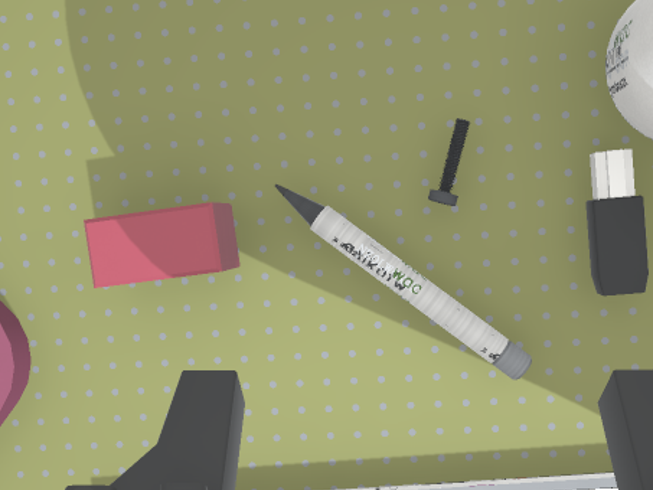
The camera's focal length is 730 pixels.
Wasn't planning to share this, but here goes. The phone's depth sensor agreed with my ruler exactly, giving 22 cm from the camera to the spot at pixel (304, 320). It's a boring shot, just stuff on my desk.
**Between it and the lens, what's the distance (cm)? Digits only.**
22

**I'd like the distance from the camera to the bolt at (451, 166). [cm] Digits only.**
20.7

